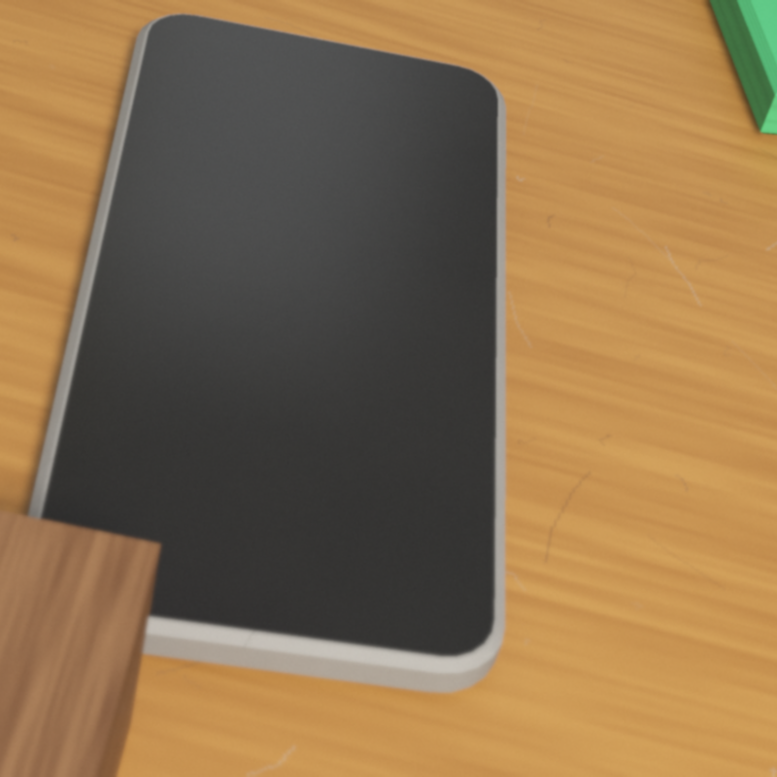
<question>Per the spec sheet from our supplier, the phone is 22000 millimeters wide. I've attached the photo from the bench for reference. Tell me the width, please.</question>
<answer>22000 millimeters can't be right. It looks like about 73 millimeters.</answer>
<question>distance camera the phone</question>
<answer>approximately 333 millimeters</answer>
